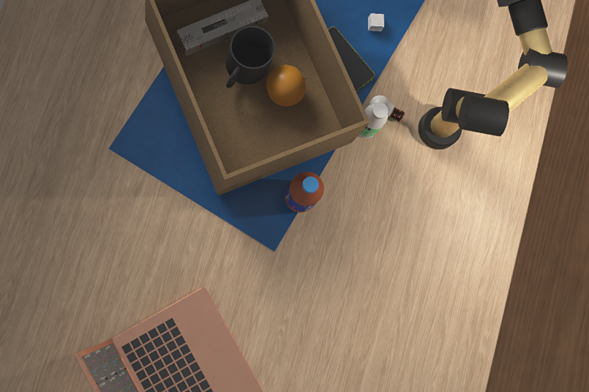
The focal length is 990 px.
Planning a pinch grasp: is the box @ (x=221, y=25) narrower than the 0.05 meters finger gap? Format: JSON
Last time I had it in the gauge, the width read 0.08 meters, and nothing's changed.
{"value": false}

